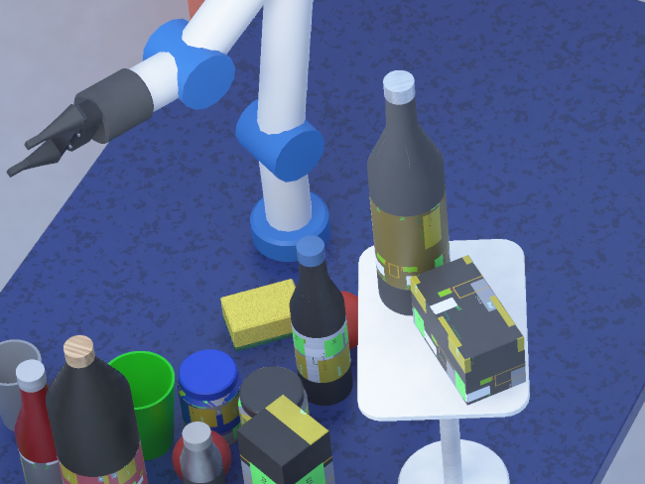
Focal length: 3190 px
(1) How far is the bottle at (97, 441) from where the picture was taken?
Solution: Roughly 10.7 feet
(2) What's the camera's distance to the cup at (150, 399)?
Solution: Roughly 11.5 feet
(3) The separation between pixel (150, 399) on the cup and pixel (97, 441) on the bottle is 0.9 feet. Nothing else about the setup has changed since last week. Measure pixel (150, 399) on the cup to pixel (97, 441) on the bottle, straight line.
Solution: 0.9 feet
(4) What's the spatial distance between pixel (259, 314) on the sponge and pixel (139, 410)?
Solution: Roughly 0.8 feet
